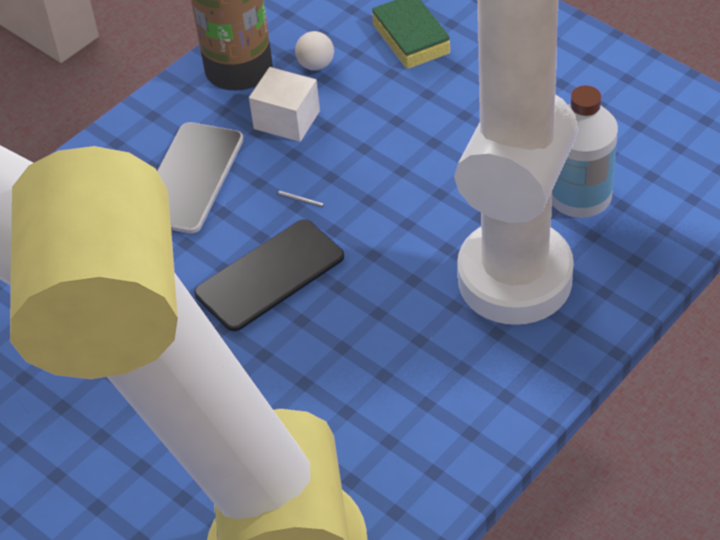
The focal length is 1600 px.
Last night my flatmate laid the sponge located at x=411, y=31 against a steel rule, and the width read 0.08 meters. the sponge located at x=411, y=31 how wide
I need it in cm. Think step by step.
Physical size = 8.0 cm (given)
There's nothing to calculate: the width is 8.0 cm.
